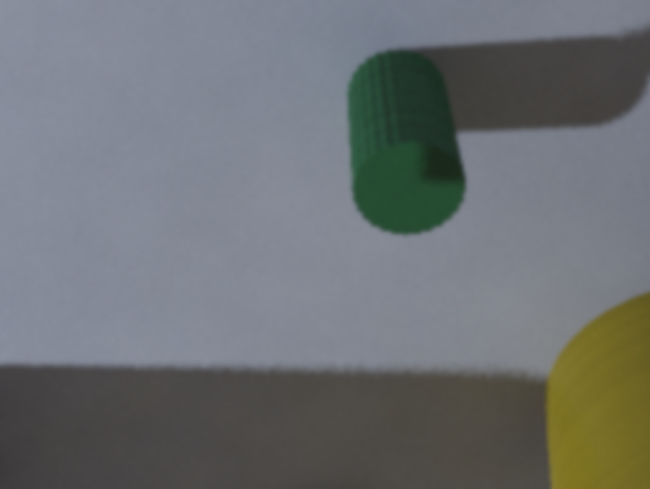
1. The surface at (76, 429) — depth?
21.4cm
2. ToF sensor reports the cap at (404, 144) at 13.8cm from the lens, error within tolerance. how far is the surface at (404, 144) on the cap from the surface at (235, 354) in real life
7.8cm
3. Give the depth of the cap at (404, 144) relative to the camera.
13.8cm
